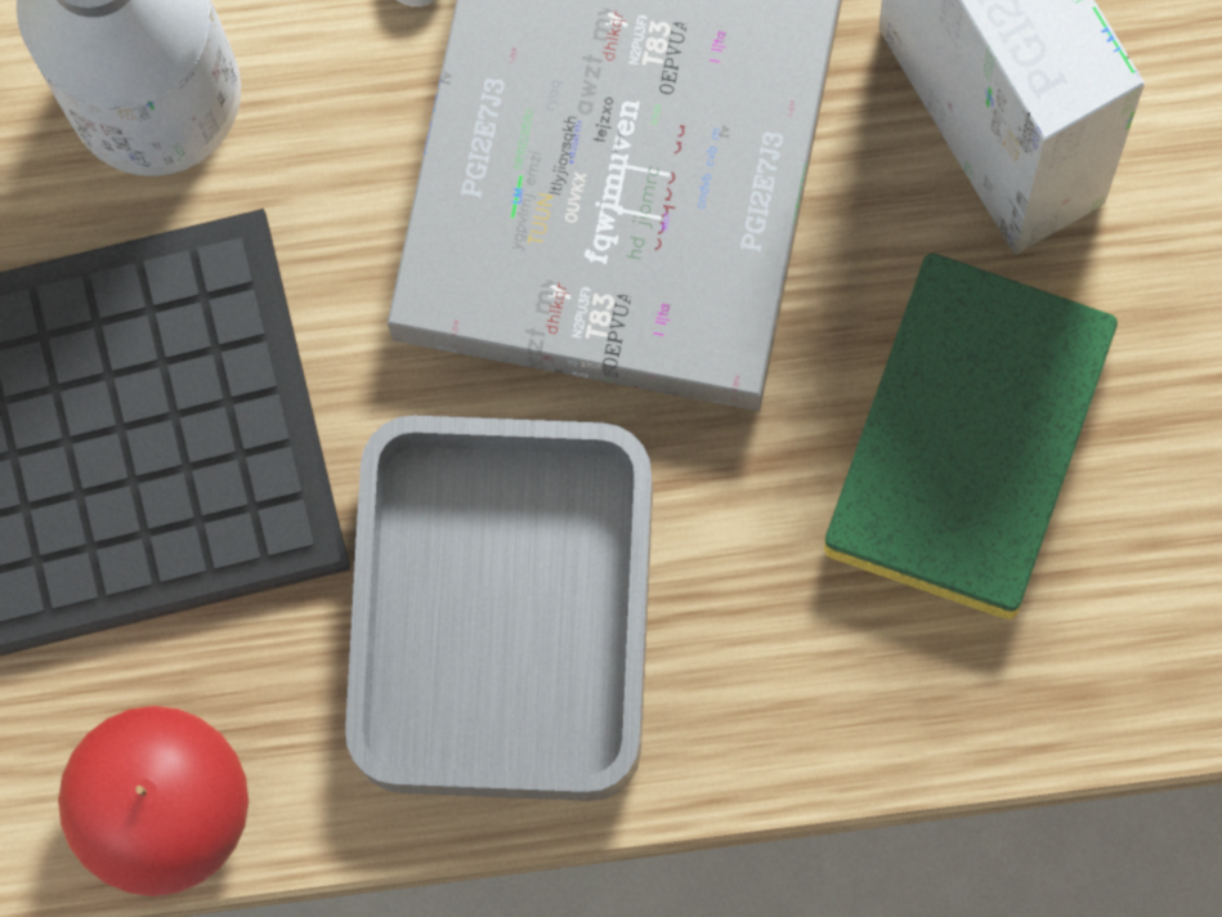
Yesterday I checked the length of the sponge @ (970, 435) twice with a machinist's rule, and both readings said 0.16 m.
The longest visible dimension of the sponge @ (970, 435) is 0.16 m.
